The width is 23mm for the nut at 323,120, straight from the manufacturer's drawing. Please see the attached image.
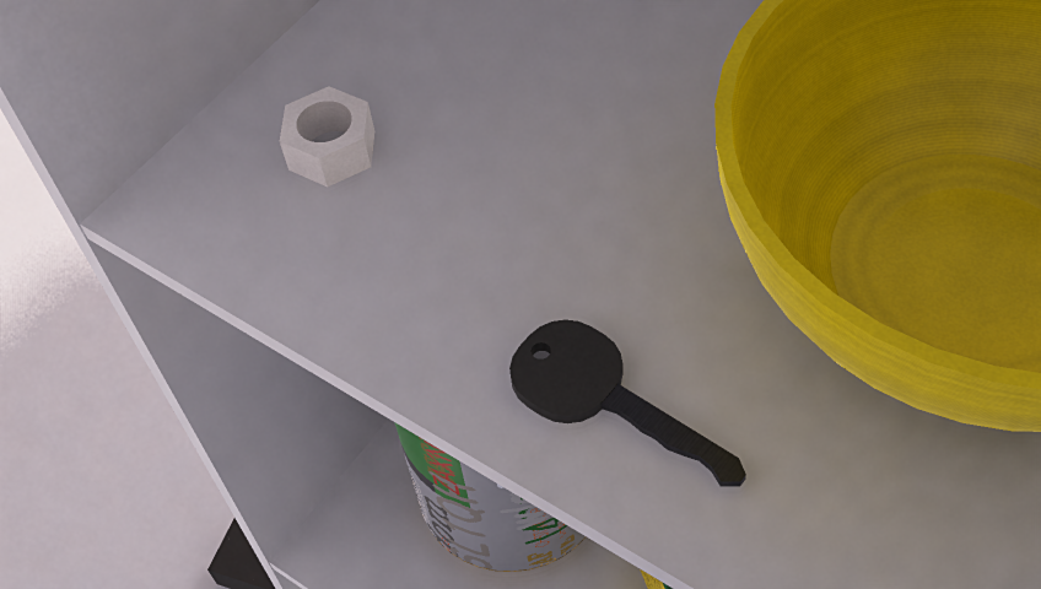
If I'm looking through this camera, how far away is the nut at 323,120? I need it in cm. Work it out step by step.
Physical size = 2.3 cm (from the question)
Endpoints: (284, 155), (371, 118)
Size in the image = sqrt((371 - 284)**2 + (155 - 118)**2) = 95 px
Focal length ~ 1300 px
Depth = focal length * physical size / size in the image = 1300 * 2.3 / 95 = 31.5 cm
